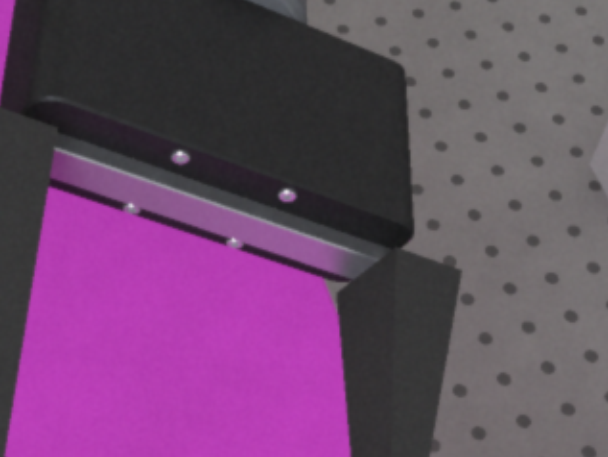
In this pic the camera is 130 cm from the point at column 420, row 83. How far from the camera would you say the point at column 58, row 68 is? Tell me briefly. The point at column 58, row 68 is at a depth of 29.1 cm.
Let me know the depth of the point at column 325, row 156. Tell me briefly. In camera coordinates, the point at column 325, row 156 has a depth of 32.2 cm.
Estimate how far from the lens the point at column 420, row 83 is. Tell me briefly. In camera coordinates, the point at column 420, row 83 has a depth of 130 cm.
